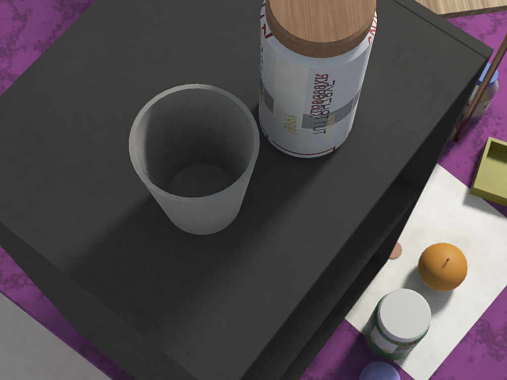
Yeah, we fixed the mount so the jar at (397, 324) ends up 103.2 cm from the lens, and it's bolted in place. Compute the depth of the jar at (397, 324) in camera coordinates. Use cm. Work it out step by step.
Depth: about 103.2 cm (your figure)
No estimate is needed, so the answer is 103.2 cm.
